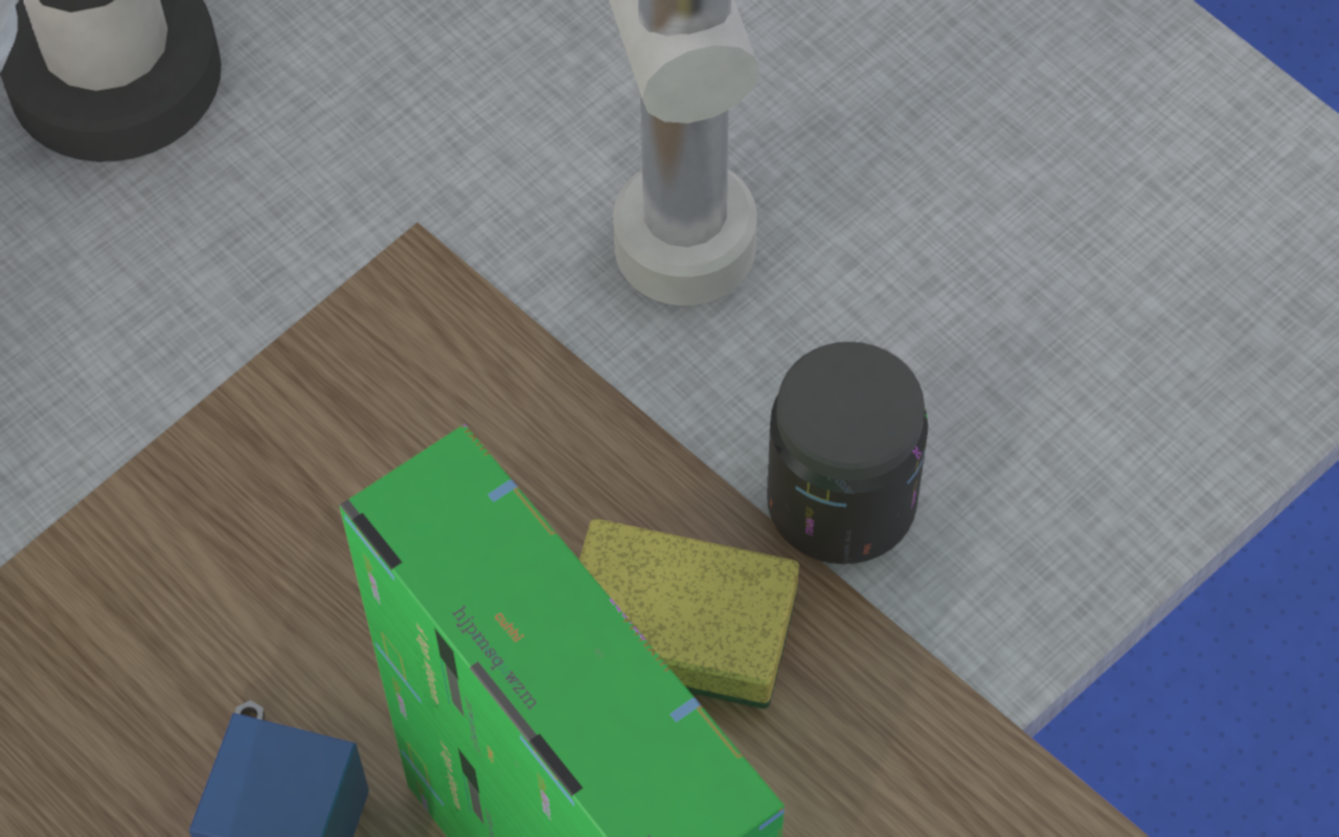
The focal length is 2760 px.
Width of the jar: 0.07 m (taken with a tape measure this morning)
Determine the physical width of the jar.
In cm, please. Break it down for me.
True size = 7.0 cm (from the question)
There's nothing to calculate: the width is 7.0 cm.
